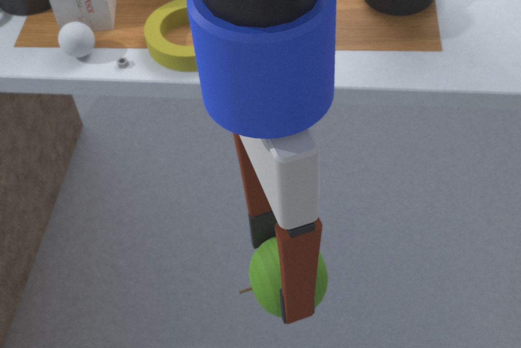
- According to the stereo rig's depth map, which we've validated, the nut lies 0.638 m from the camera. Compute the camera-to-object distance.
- 0.638 m
